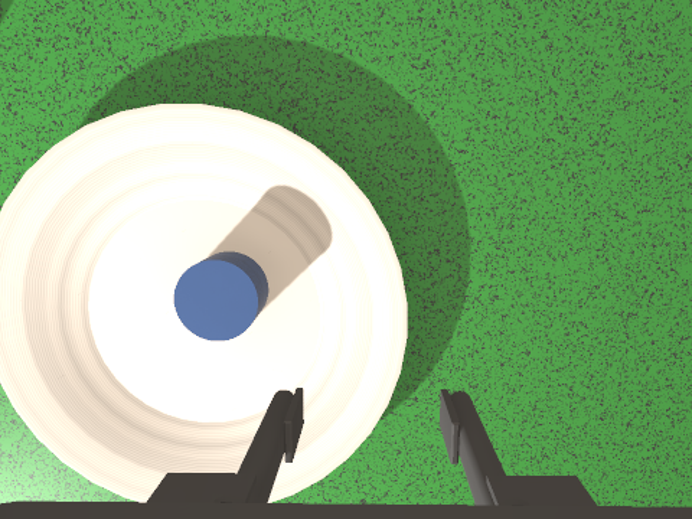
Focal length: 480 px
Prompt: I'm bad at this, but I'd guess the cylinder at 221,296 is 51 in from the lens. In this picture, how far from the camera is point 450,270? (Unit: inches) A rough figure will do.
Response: 12 in

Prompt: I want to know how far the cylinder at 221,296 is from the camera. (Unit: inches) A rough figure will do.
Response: 11 in

